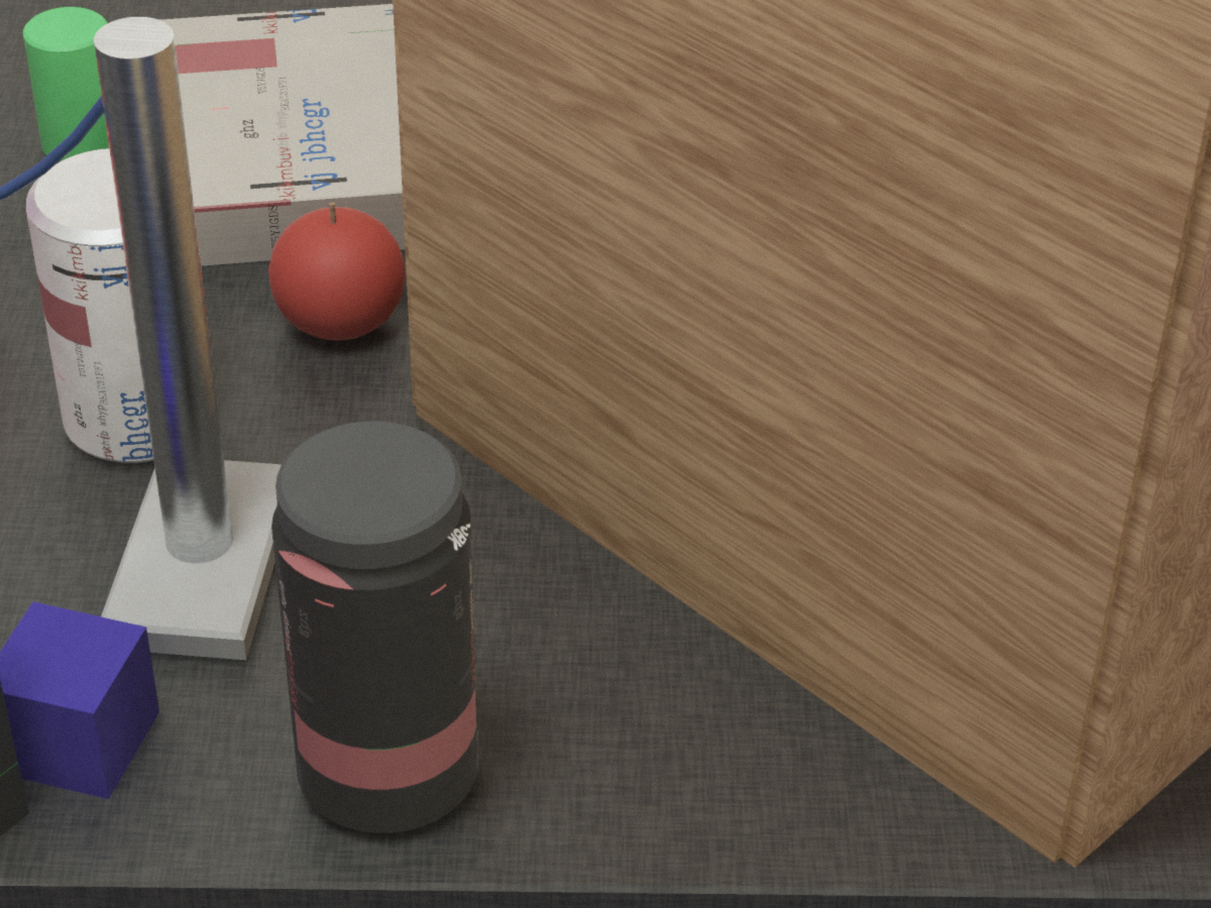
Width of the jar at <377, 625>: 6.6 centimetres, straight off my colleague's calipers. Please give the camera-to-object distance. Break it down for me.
Physical size = 6.6 cm (from the question)
Endpoints: (283, 630), (473, 624)
Size in the image = √((473 - 283)² + (630 - 624)²) = 190 px
Focal length ≈ 2460 px
Depth = focal length · physical size / size in the image = 2460 · 6.6 / 190 = 85.5 cm
